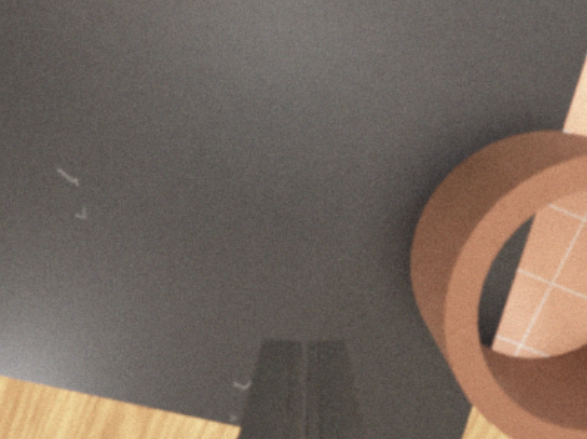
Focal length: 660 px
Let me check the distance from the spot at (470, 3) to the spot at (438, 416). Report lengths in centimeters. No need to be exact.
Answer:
~15 cm.
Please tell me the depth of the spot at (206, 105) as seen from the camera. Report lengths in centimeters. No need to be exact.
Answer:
~22 cm.
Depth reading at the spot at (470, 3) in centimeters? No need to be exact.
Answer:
~22 cm.
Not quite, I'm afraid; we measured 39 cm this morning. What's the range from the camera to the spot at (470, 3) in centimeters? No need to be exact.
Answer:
39 cm.
